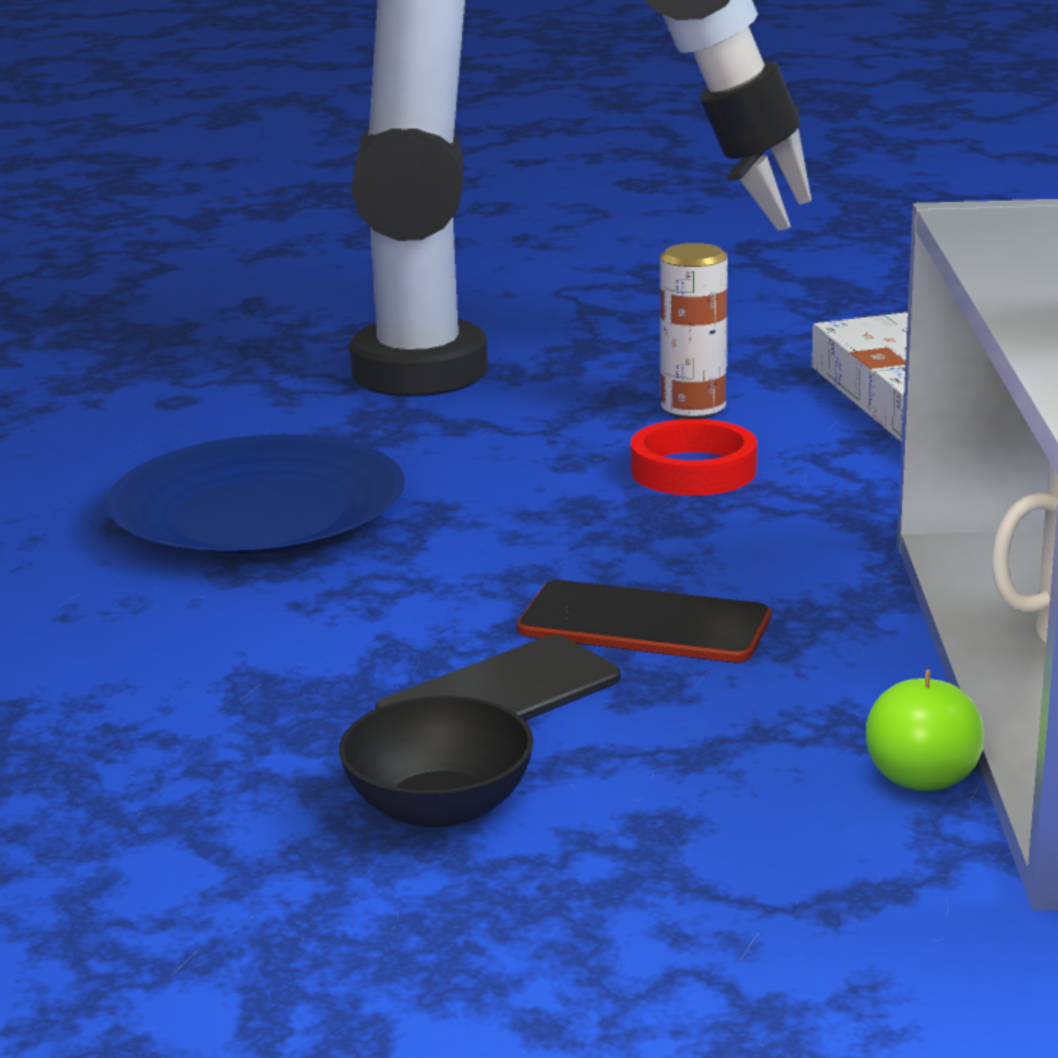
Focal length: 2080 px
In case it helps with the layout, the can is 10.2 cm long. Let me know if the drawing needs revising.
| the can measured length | 10.2 cm. |
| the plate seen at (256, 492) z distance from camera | 114.6 cm. |
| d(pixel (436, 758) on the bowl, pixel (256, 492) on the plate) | 32.1 cm. |
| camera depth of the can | 120.5 cm. |
